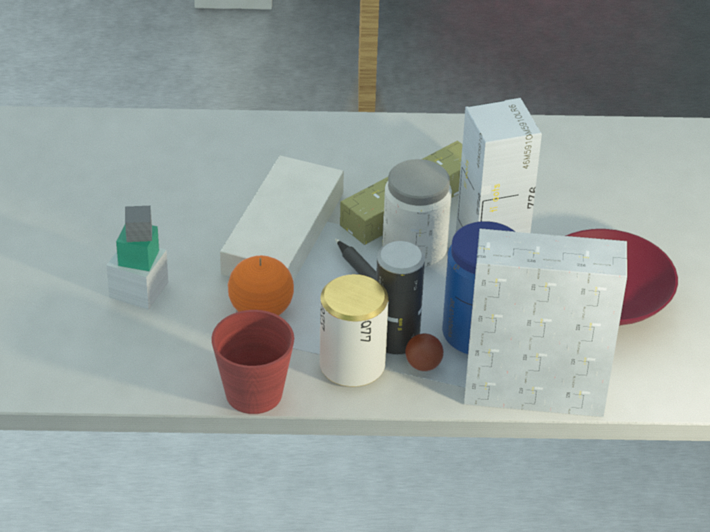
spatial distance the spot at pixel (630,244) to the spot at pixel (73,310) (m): 0.7
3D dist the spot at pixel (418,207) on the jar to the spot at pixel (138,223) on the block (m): 0.3
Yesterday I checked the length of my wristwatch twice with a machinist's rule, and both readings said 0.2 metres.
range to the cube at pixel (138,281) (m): 2.1
